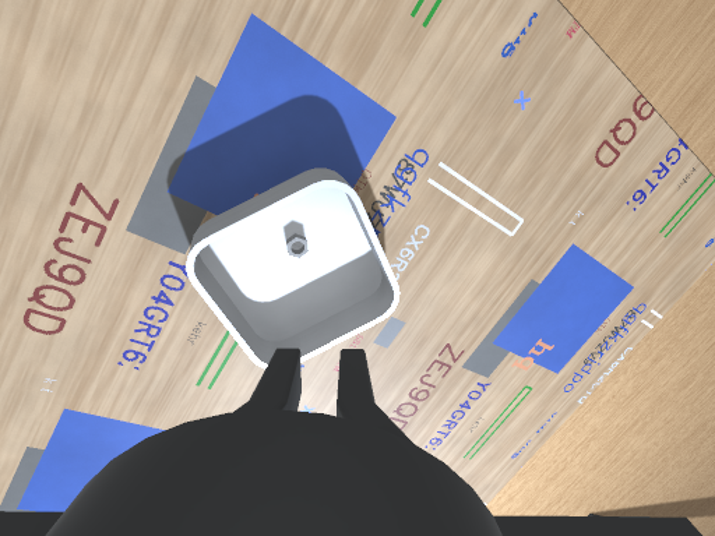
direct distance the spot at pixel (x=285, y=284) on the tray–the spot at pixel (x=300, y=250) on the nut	3.5 cm
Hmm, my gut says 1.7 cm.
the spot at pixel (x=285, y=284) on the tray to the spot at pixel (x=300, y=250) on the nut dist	3.5 cm
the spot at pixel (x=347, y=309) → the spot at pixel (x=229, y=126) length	17.9 cm
